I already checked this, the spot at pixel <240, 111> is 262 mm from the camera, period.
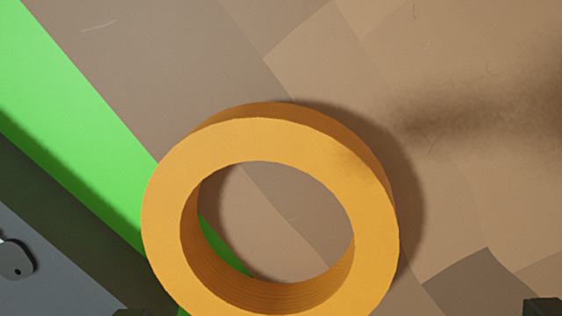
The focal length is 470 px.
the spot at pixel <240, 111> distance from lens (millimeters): 262
